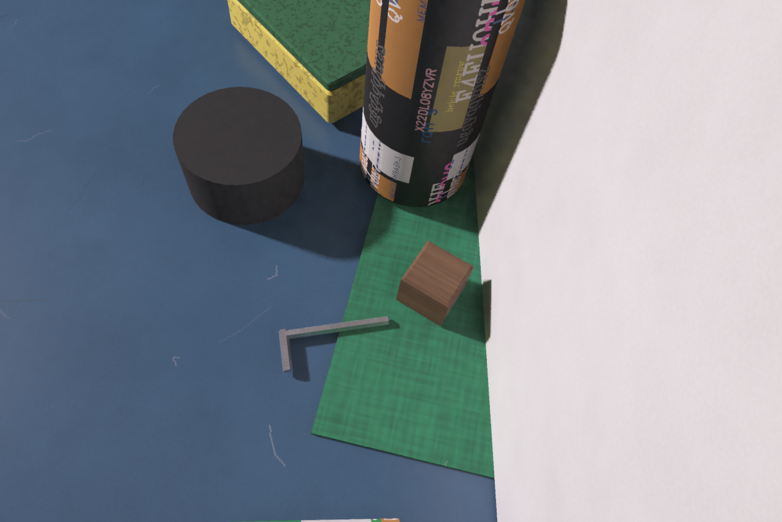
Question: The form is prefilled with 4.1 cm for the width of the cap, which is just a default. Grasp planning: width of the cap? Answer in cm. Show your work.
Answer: Depth ~ 24.7 cm
Edges: (179, 161), (302, 150)
Apparent size = sqrt((302 - 179)**2 + (161 - 150)**2) = 123 px
Focal length ~ 580 px
Actual size = depth * apparent size / focal length = 24.7 * 123 / 580 = 5.2 cm
